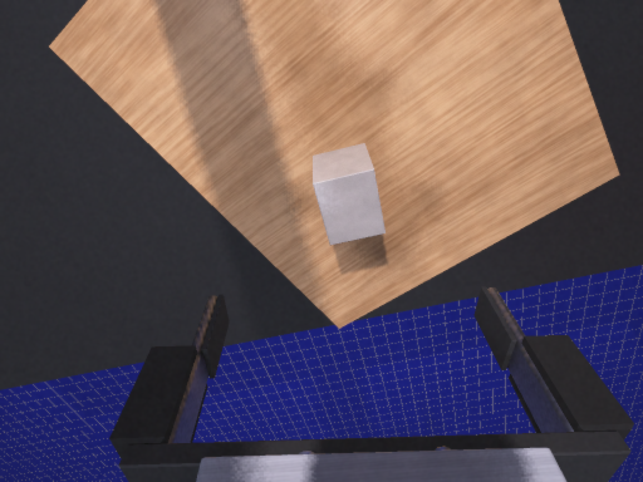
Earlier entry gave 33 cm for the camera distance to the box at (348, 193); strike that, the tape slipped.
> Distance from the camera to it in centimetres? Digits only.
33.1
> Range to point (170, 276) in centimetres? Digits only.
46.7
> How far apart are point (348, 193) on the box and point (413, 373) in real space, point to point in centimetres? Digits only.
148.2
